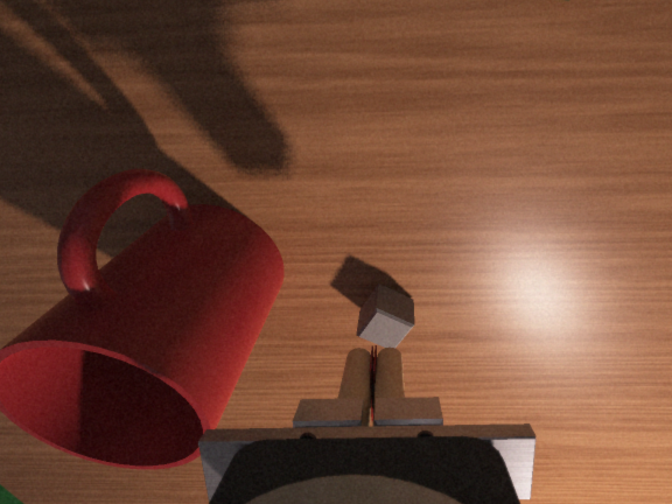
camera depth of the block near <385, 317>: 0.201 meters
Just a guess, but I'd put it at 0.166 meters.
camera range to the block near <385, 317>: 0.201 meters
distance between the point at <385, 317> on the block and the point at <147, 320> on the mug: 0.114 meters
